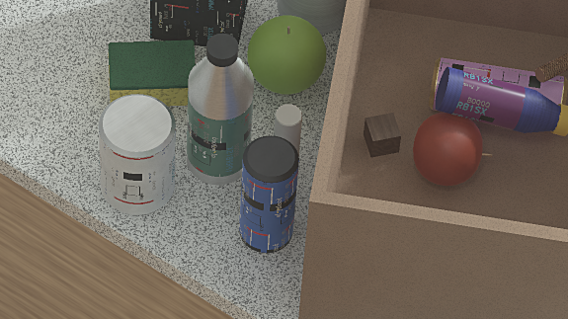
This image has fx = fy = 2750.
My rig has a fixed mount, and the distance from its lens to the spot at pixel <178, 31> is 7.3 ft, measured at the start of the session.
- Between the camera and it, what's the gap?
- 7.3 ft.
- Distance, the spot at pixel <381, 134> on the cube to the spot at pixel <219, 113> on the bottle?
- About 0.5 ft.
